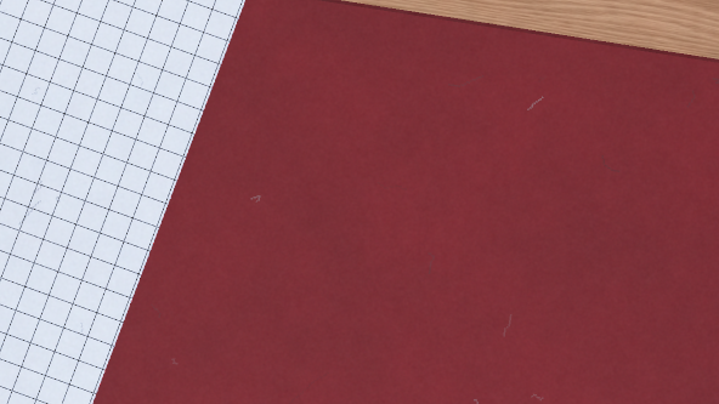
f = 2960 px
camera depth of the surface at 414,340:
113.8 centimetres.
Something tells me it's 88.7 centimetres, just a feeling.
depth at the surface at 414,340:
113.8 centimetres.
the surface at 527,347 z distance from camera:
113.9 centimetres.
